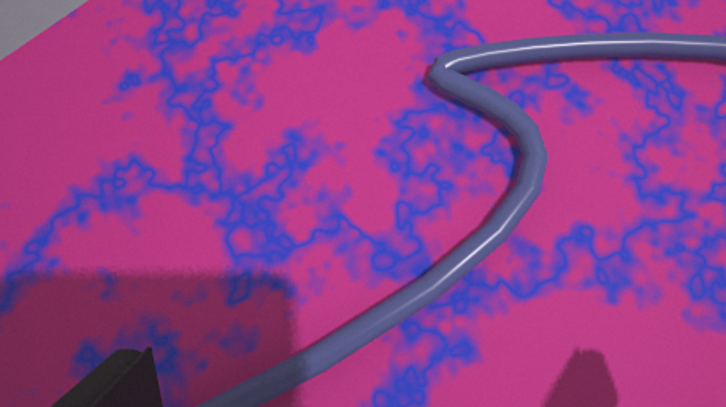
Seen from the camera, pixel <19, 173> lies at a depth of 145 millimeters.
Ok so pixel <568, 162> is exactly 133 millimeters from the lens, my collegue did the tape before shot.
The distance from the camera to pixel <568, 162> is 133 millimeters.
